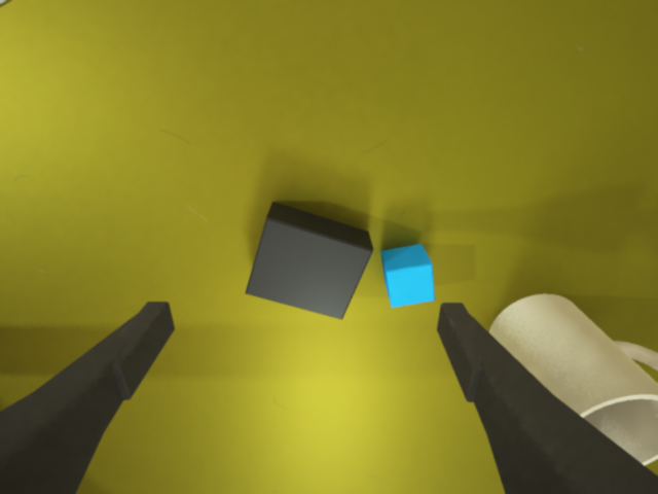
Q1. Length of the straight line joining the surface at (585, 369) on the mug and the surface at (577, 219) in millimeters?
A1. 91

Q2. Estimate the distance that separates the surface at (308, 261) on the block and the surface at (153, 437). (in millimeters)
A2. 241

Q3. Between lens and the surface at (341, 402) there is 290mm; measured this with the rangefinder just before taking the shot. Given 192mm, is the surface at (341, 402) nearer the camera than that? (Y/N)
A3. N

